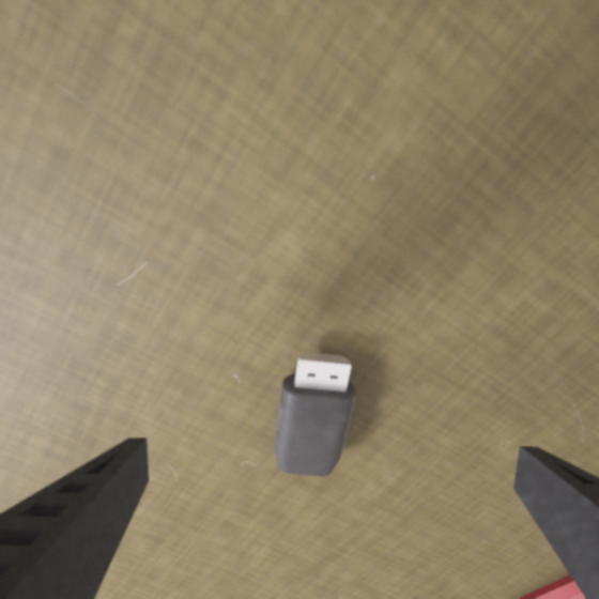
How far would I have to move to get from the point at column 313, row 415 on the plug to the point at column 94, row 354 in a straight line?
About 6.4 cm
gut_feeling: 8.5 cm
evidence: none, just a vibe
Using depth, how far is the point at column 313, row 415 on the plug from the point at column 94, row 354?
About 6.4 cm
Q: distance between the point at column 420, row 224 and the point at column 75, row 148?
About 8.1 cm
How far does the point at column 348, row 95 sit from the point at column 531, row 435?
About 11.6 cm
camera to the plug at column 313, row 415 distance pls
About 11.3 cm
